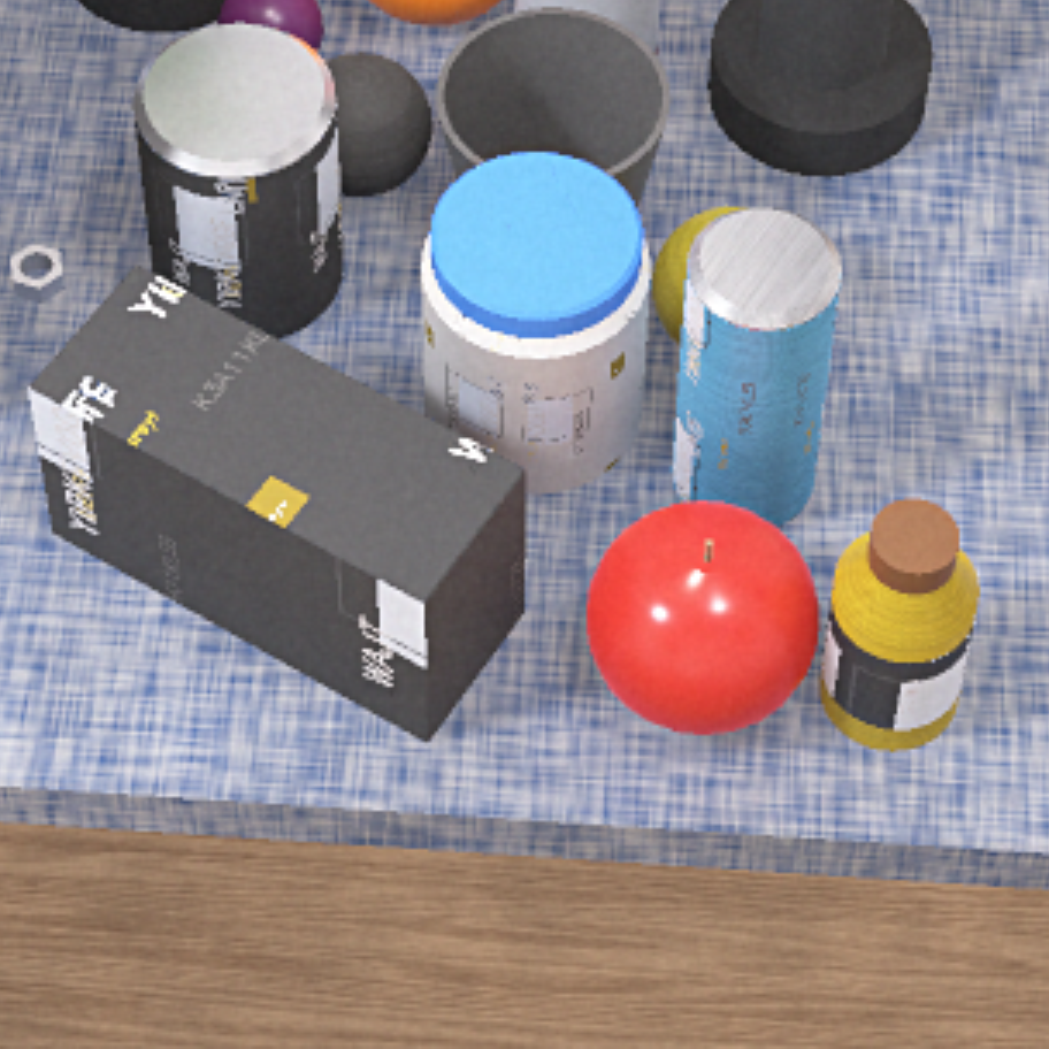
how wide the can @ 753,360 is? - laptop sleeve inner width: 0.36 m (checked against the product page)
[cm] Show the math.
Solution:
Depth: about 125.9 cm
Opposite edges: (682, 355), (826, 373)
Size in the image = sqrt((826 - 682)^2 + (373 - 355)^2) = 145 px
Focal length: about 3610 px
Physical size = depth * size in the image / focal length = 125.9 * 145 / 3610 = 5.1 cm
